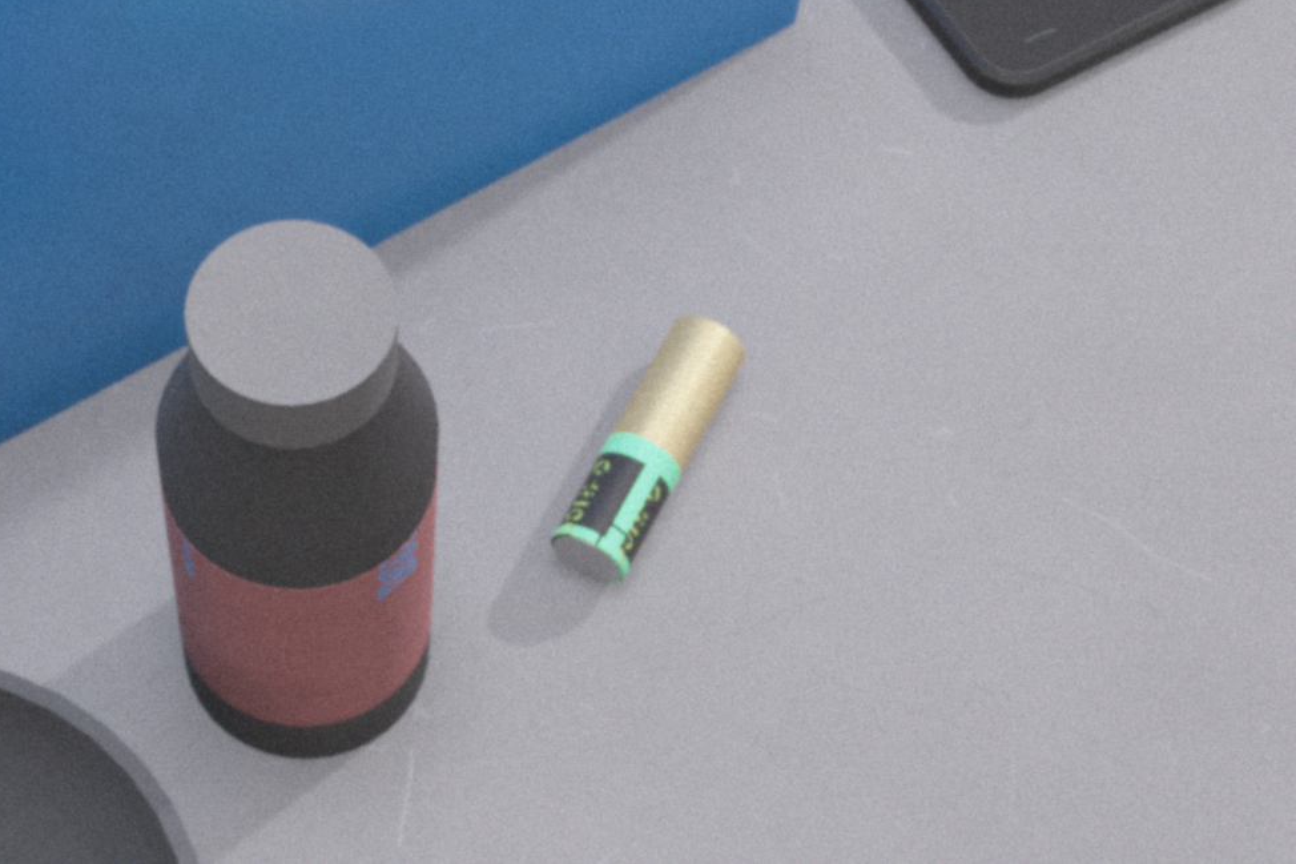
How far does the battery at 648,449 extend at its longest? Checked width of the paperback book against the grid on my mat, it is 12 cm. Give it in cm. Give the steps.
Distance ≈ 53.1 cm
Edge pixels: (579, 573), (717, 324)
Apparent size = √((717 - 579)² + (573 - 324)²) = 285 px
Focal length ≈ 3020 px
Real size = distance · apparent size / focal length = 53.1 · 285 / 3020 = 5.0 cm
